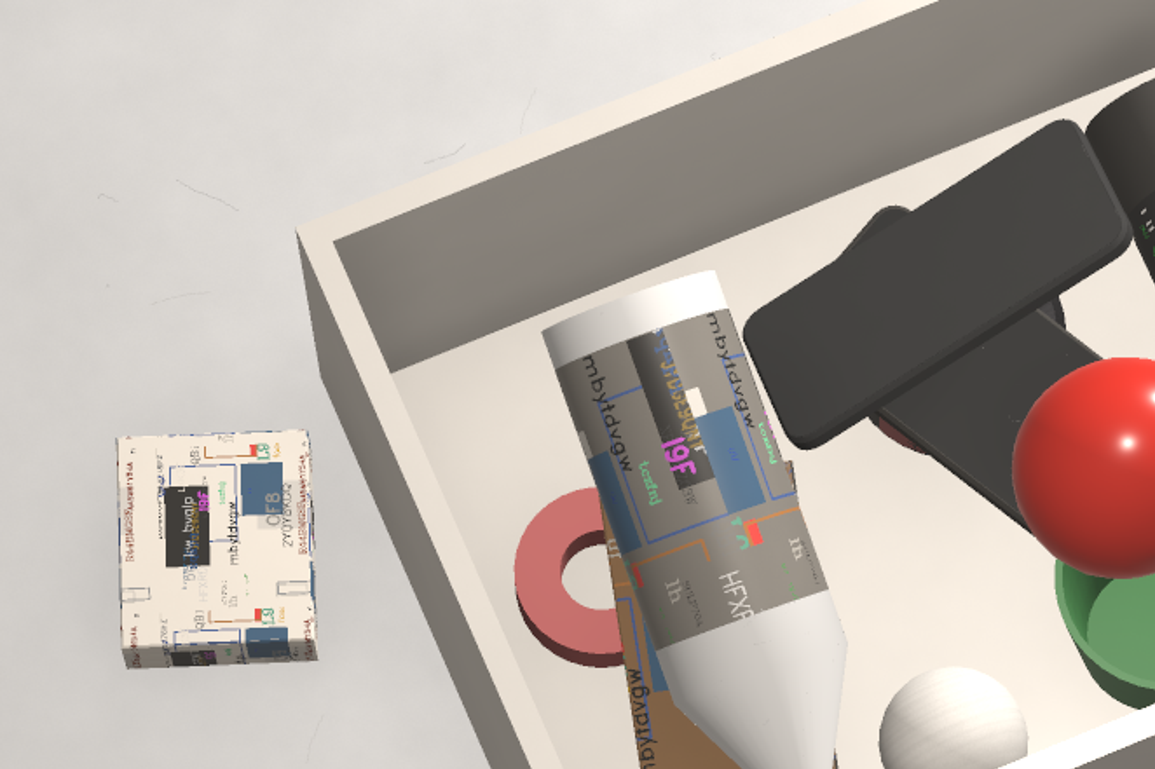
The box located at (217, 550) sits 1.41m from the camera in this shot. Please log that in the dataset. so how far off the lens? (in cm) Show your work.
Distance = 141.0 cm (given)
Answer: 141.0 cm
